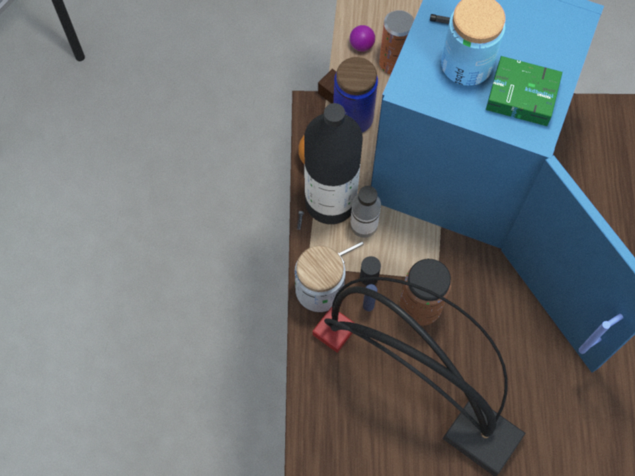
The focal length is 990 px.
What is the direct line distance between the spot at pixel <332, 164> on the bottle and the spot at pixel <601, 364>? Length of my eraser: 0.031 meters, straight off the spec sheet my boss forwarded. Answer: 0.53 meters
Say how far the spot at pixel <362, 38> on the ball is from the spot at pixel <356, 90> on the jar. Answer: 0.2 meters
